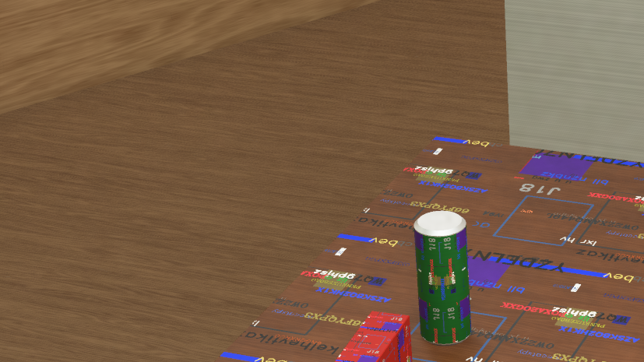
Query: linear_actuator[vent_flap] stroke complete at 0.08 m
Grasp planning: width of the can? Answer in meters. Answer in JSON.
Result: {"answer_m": 0.05}
